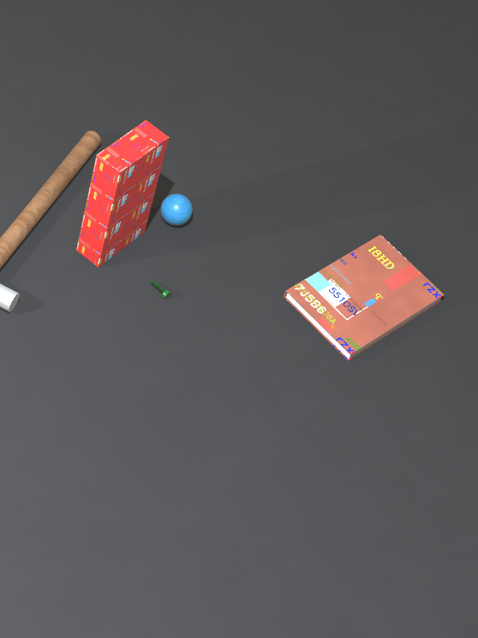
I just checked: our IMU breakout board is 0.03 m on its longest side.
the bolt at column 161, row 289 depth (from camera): 2.22 m.
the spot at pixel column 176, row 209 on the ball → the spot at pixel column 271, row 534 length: 0.48 m.
